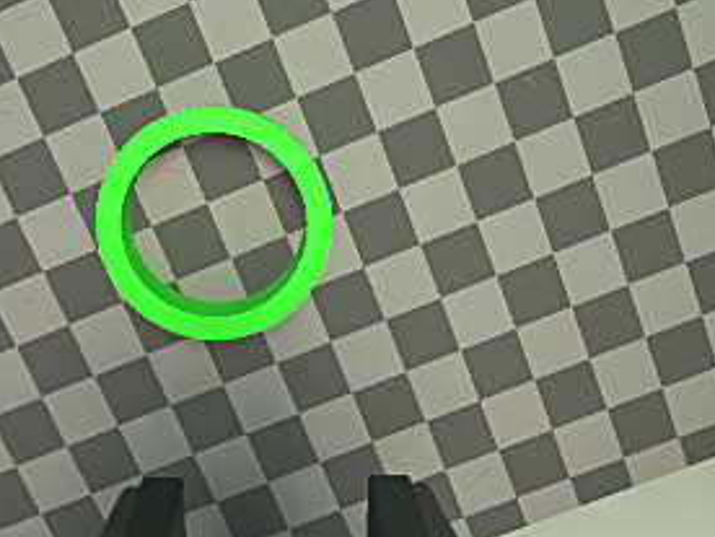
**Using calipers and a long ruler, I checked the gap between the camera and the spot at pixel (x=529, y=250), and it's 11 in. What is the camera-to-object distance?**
11 in

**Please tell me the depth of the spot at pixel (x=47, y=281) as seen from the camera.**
about 10.4 in

